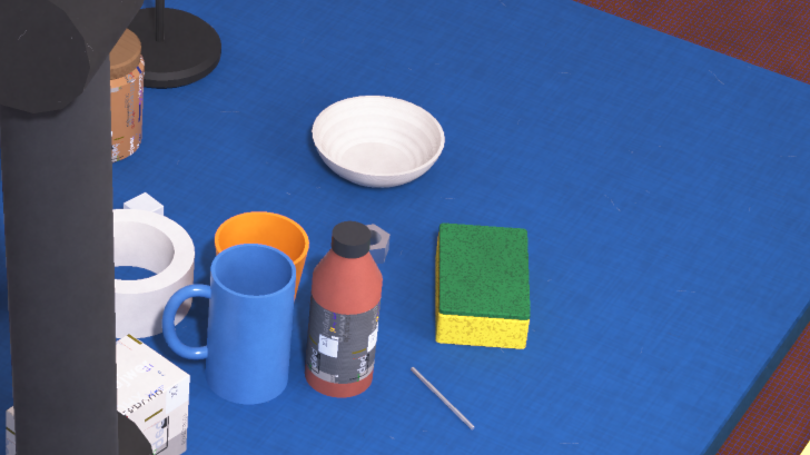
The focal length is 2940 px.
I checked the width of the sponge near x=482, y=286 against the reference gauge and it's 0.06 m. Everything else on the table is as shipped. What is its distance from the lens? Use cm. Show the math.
Actual span = 6.0 cm, as given
Endpoints: (435, 282), (528, 289)
Span in pixels = sqrt((528 - 435)**2 + (289 - 282)**2) = 93 px
Depth = focal length * actual span / span in pixels = 2940 * 6.0 / 93 = 189.7 cm
